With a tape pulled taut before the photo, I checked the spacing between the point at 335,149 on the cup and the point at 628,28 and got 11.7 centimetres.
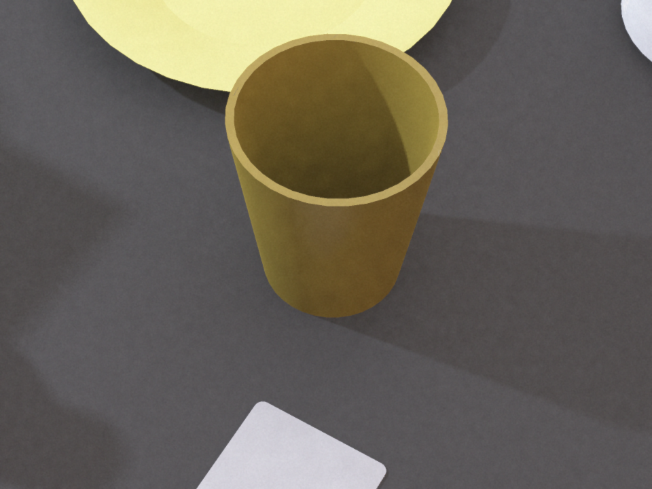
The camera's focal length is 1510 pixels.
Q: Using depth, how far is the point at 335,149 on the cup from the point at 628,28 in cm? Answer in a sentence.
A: As the crow flies, the point at 335,149 on the cup to the point at 628,28 is 11.7 centimetres.
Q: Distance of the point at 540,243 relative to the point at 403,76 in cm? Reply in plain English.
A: Straight-line distance, the point at 403,76 to the point at 540,243: 7.5 centimetres.
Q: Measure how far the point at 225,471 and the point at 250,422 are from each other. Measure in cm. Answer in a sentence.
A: As the crow flies, the point at 225,471 to the point at 250,422 is 1.6 centimetres.
